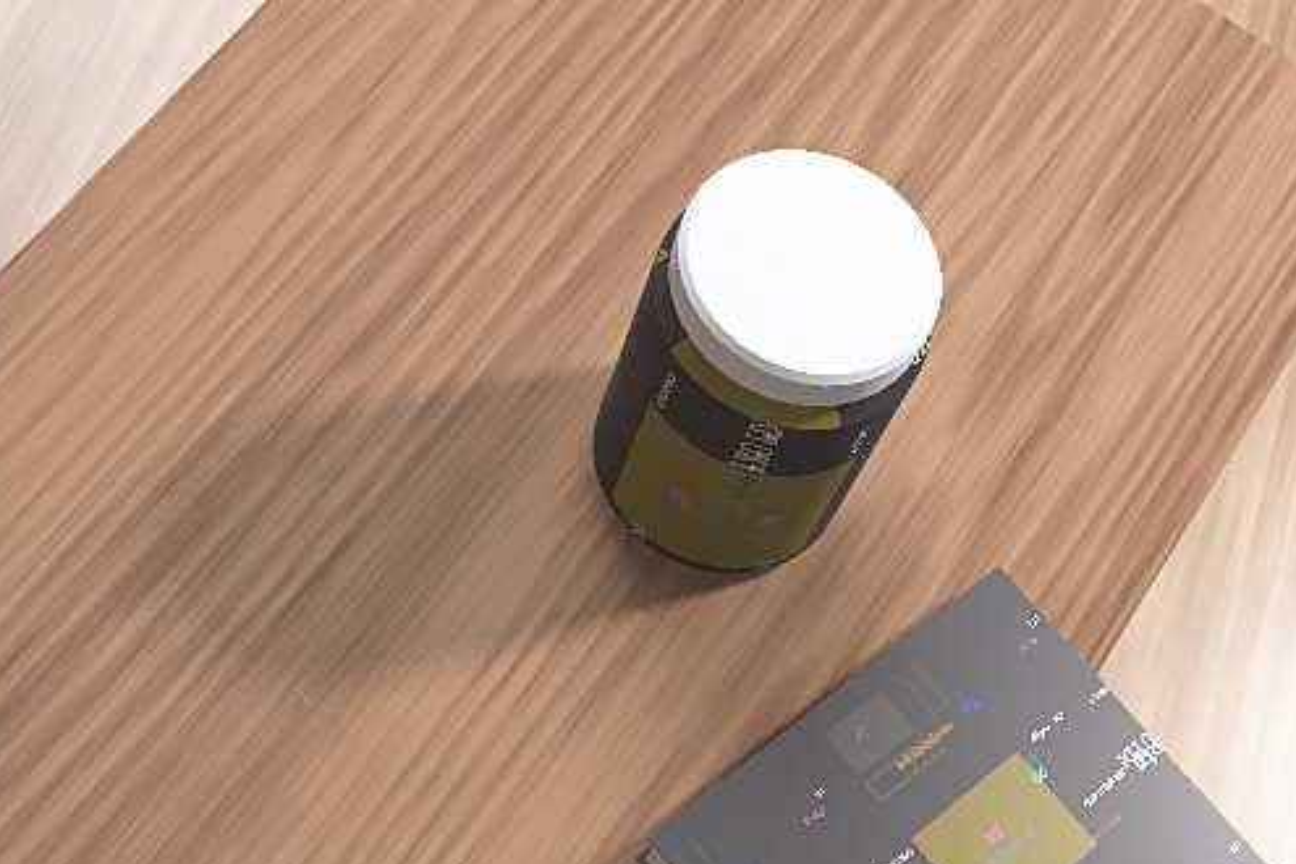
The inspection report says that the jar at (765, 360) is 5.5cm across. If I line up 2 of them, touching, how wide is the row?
That would be 11cm.

